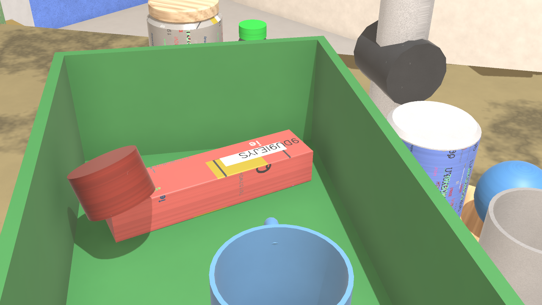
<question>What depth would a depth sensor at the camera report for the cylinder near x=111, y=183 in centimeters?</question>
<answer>Roughly 41.5 cm.</answer>
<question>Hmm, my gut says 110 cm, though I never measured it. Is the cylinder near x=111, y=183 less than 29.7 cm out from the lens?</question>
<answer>no</answer>
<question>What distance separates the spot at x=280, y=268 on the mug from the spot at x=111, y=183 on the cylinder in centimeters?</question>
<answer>14 cm</answer>
